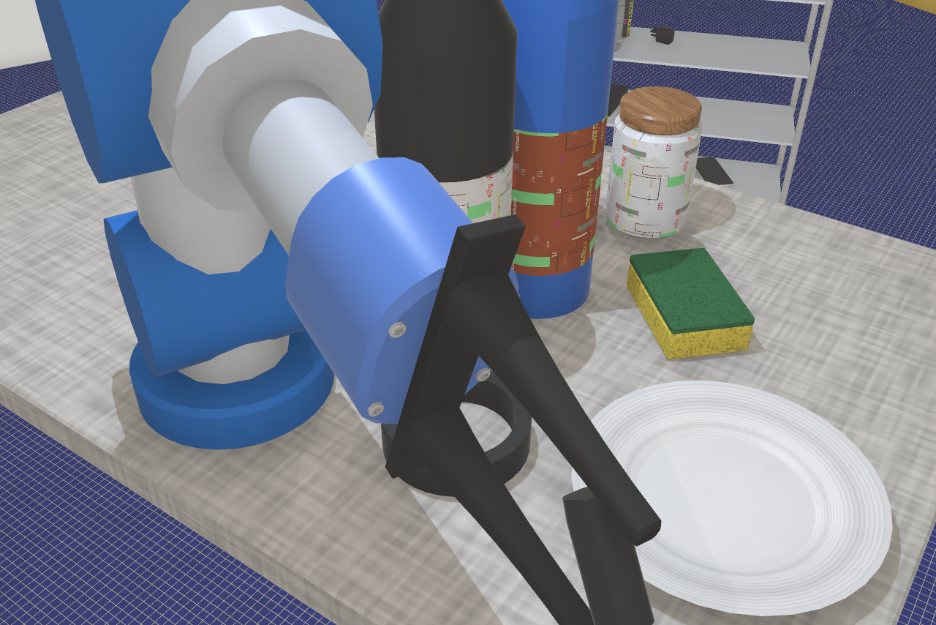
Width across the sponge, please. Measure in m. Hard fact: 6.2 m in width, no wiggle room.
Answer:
It looks closer to 0.069 m, so I'd double-check that 6.2 m.
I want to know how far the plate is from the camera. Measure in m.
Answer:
About 0.567 m.
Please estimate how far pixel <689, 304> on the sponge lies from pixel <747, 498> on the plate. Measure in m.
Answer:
About 0.165 m.
